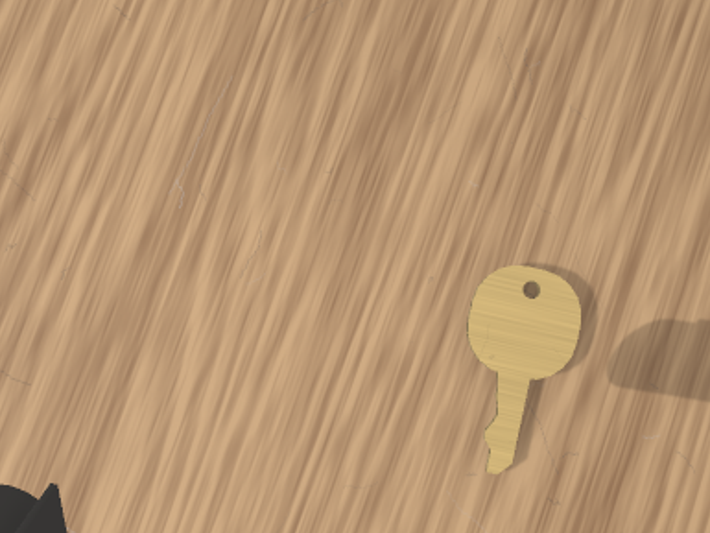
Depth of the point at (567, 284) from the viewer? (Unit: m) about 0.163 meters
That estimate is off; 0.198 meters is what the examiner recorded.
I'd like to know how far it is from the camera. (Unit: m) 0.198 meters
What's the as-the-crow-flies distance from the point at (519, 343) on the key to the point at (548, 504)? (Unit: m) about 0.045 meters
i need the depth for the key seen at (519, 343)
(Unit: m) about 0.197 meters
